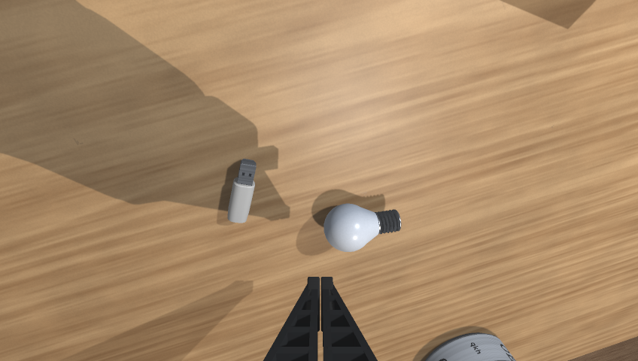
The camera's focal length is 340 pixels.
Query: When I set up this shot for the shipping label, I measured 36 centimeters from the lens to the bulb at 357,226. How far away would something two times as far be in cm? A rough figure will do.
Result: 72 centimeters
